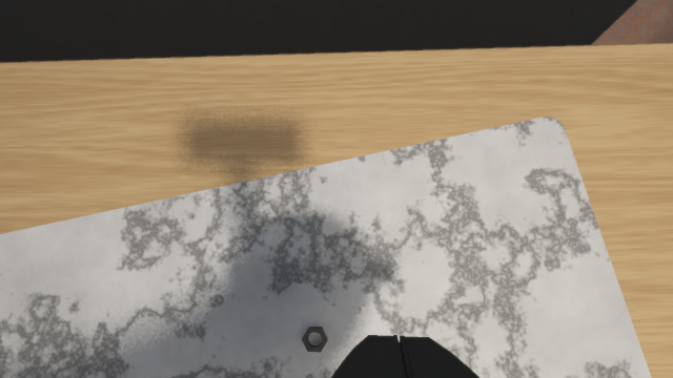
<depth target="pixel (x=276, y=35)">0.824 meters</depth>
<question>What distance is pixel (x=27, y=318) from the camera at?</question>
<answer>0.31 meters</answer>
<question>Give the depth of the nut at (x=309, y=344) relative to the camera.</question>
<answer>0.294 meters</answer>
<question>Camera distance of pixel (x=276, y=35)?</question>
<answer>0.824 meters</answer>
